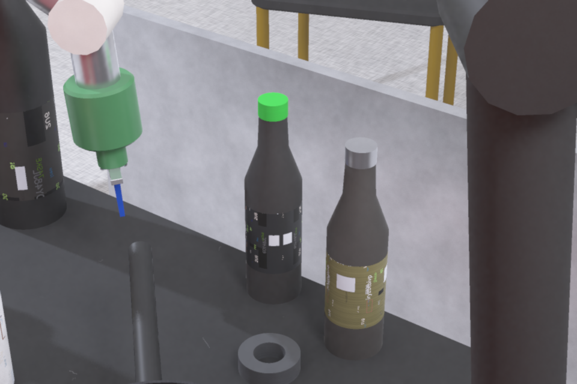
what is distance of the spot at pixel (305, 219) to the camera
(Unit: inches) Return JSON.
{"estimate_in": 59.6}
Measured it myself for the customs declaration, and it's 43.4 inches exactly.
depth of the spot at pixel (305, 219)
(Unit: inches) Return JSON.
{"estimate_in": 43.4}
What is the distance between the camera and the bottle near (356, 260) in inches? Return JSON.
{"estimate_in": 31.1}
